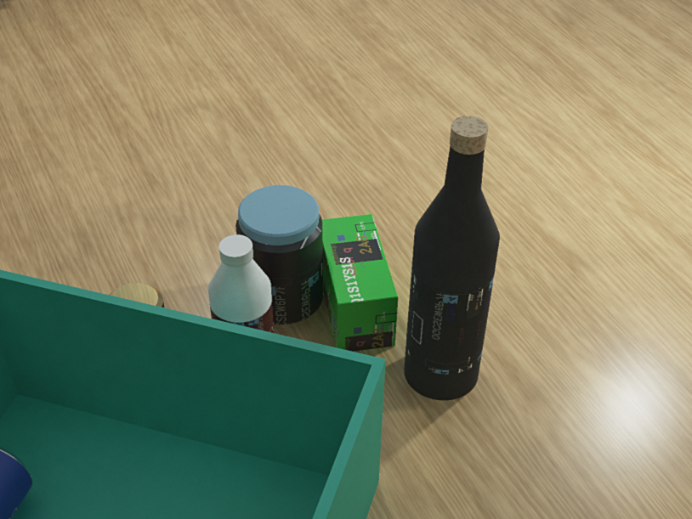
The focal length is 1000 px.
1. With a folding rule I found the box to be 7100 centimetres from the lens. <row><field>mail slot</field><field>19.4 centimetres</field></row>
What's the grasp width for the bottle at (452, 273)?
7.4 centimetres, roughly.
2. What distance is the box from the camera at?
I think there's been a mix-up: it looks like 100.5 centimetres, not 7100 centimetres.
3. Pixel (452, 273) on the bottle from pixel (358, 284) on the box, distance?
Just about 15.5 centimetres.
